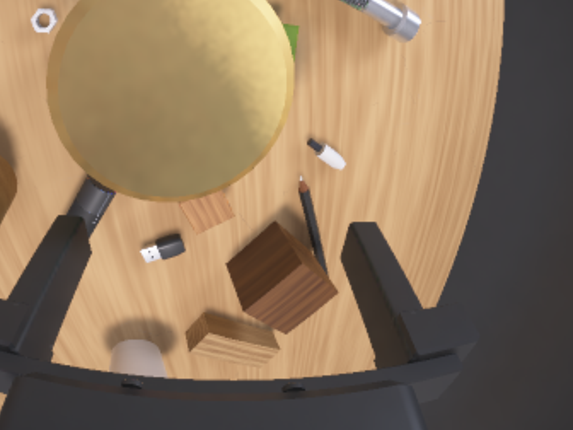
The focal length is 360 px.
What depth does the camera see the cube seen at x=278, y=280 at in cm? 23.4
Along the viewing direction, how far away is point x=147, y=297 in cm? 26.7
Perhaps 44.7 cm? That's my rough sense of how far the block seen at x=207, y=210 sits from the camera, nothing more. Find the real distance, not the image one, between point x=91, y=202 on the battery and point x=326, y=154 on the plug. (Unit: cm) 15.6
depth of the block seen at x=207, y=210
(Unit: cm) 21.2
